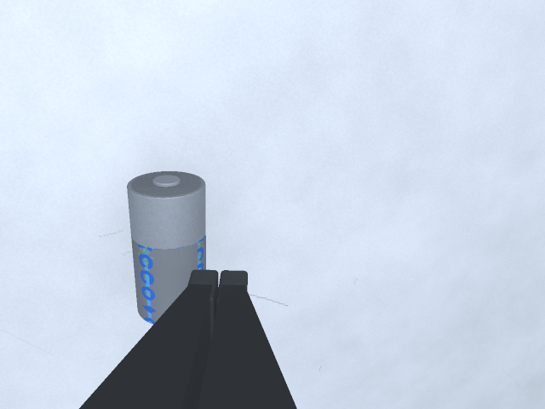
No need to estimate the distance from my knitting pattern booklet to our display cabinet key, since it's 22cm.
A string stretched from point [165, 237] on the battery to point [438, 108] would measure 12.5cm.
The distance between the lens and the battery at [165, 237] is 13.4cm.
